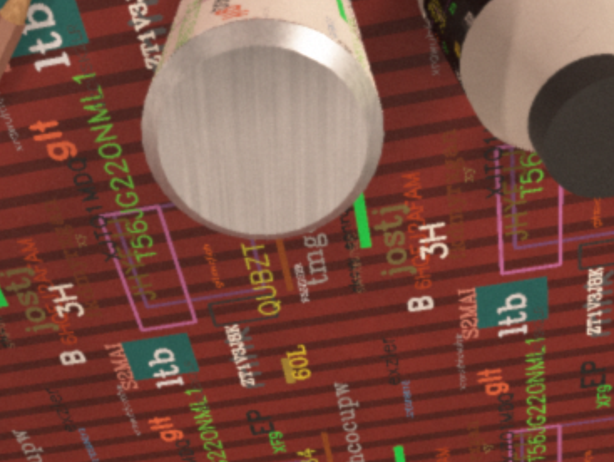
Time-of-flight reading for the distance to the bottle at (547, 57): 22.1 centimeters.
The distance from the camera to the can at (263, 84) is 19.1 centimeters.
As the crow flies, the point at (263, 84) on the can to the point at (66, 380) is 32.8 centimeters.
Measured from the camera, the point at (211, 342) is 44.8 centimeters away.
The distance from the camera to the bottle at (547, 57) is 22.1 centimeters.
